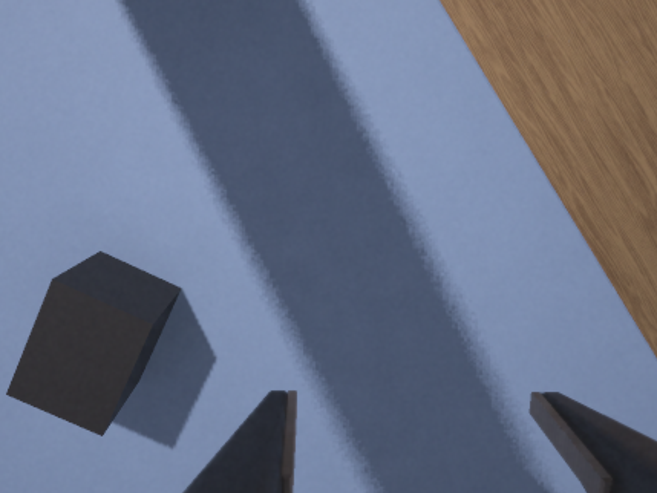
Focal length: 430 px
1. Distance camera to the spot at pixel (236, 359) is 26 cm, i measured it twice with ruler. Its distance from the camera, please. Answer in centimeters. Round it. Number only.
26
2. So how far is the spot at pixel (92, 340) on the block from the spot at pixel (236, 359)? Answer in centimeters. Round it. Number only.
8
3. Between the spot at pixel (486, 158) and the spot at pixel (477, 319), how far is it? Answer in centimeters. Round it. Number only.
9
